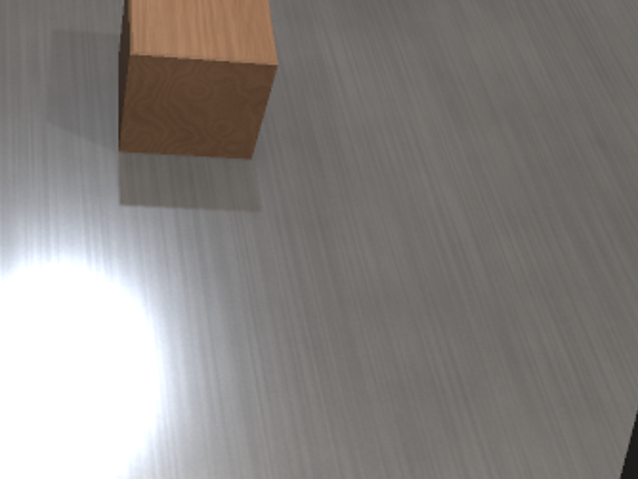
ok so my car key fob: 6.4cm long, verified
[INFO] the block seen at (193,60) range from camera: 25.4cm
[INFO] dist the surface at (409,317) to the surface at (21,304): 10.5cm
